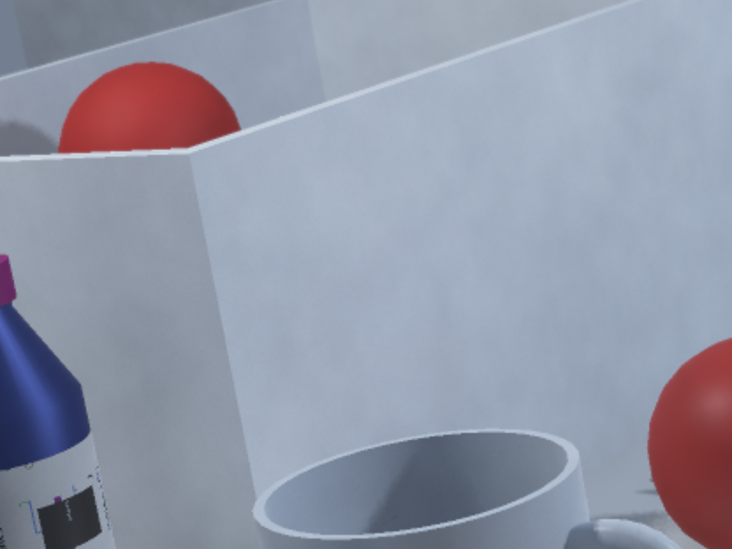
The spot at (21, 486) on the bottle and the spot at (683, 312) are 34.3 centimetres apart.
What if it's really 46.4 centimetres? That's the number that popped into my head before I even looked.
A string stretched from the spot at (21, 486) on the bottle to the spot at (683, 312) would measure 34.3 centimetres.
